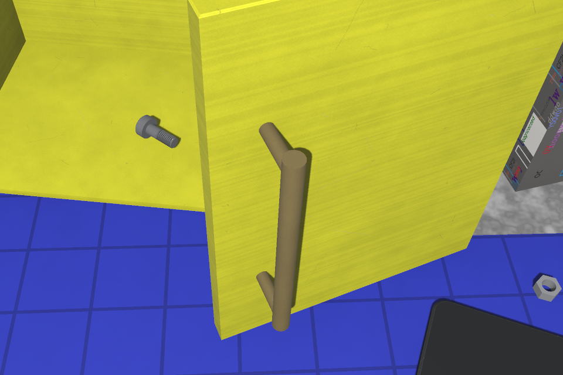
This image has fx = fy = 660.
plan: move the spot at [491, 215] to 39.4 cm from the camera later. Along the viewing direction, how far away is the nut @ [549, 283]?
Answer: 49 cm.
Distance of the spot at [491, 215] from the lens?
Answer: 53.2 cm.
